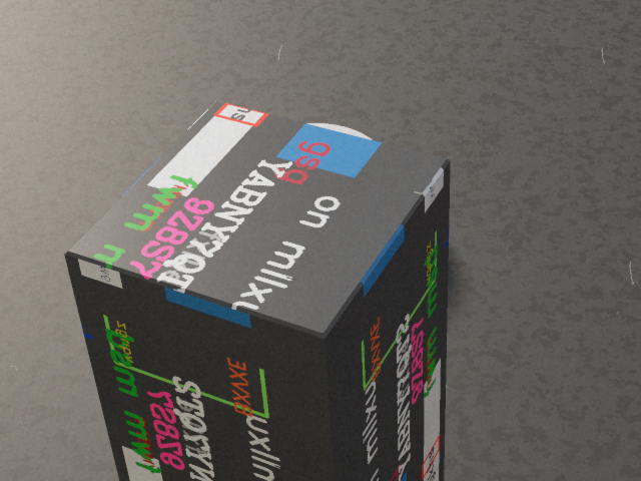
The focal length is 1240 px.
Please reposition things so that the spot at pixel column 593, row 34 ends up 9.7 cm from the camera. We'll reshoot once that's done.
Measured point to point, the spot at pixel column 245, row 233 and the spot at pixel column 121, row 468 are 9.5 cm apart.
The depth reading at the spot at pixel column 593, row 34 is 76.6 cm.
